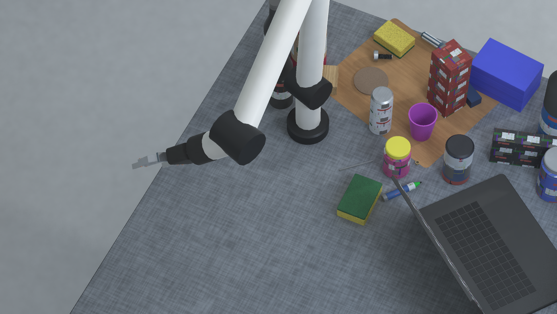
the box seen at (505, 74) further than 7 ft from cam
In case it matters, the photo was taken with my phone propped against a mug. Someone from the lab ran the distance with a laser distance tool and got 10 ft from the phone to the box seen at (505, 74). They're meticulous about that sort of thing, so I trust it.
yep
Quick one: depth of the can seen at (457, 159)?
9.6 ft.
